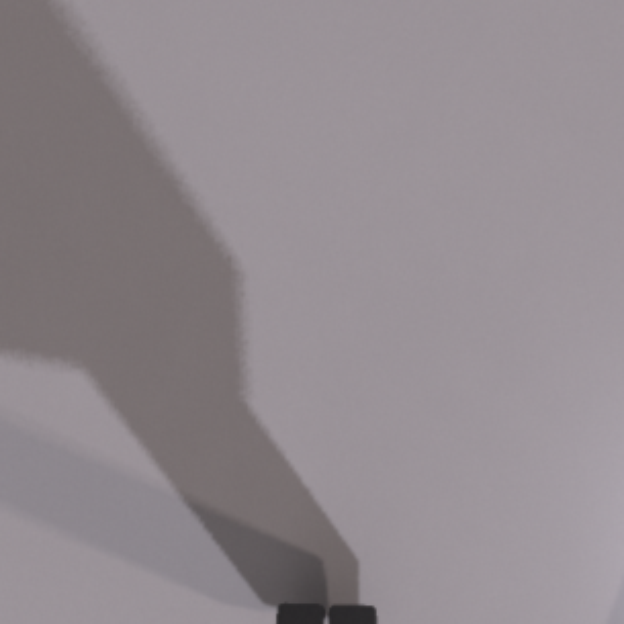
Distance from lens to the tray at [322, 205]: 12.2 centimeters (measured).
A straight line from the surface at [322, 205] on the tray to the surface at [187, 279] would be 2.7 centimeters long.
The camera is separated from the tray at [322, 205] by 12.2 centimeters.
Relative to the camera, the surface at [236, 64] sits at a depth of 11.5 centimeters.
